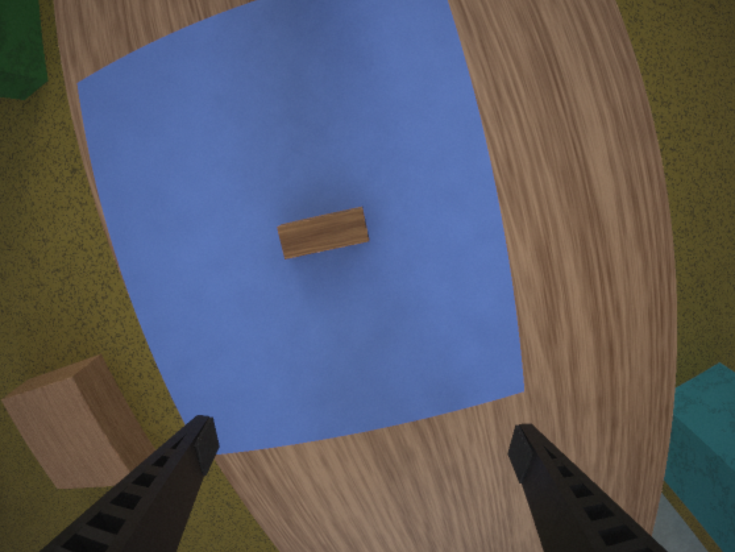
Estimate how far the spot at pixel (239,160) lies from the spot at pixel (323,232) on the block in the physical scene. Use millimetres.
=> 121 millimetres.
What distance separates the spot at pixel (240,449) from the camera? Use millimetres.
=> 481 millimetres.
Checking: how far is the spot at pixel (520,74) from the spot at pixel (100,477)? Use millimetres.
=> 1849 millimetres.
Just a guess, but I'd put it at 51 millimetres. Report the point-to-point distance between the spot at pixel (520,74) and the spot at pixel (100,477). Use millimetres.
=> 1849 millimetres.
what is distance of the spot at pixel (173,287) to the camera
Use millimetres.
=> 425 millimetres.
